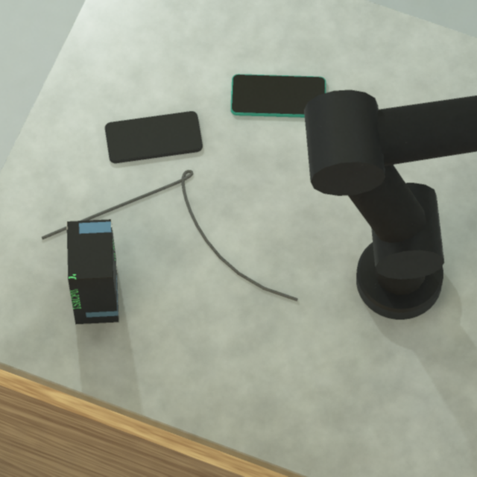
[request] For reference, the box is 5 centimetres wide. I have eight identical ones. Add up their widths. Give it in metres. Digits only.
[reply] 0.4
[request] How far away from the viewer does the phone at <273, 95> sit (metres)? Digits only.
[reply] 2.62
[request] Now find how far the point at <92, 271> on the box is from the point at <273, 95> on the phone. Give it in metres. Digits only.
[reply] 0.35
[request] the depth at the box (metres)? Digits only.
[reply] 2.4
